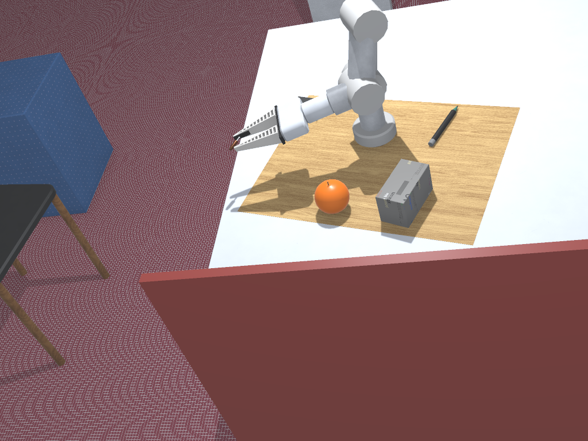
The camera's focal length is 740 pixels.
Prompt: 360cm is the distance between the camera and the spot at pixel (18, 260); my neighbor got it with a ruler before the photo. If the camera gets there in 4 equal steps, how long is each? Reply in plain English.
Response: That would be 90cm.

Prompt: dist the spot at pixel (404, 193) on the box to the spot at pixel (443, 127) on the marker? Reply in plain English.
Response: I get 36cm.

